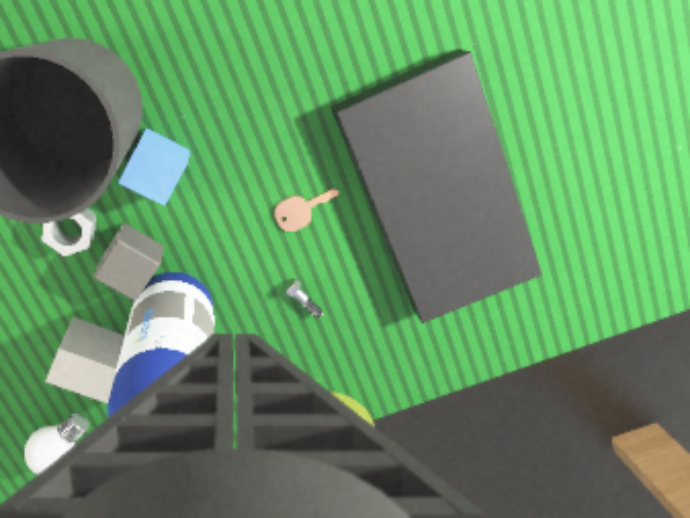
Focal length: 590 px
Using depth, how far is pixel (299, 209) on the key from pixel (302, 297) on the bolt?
roughly 2.6 inches
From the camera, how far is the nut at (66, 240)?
roughly 15 inches
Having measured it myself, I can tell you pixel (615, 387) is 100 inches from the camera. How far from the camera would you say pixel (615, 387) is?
100 inches
